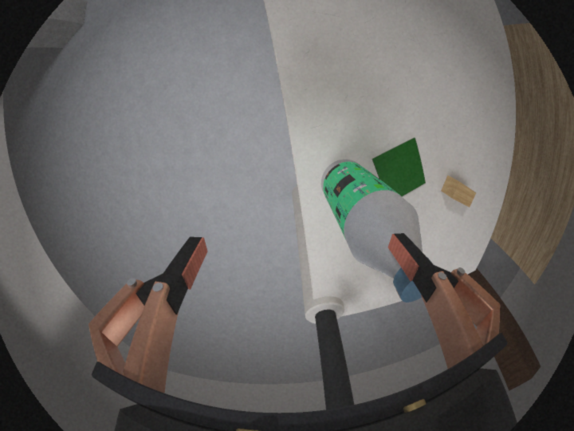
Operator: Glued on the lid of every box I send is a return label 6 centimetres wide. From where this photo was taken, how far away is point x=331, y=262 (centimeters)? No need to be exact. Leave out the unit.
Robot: 33
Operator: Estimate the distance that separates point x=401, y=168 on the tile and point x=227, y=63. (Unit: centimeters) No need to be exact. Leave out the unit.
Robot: 87
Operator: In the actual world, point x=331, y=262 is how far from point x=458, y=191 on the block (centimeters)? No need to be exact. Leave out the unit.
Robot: 26
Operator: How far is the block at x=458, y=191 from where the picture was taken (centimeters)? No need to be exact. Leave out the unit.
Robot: 23
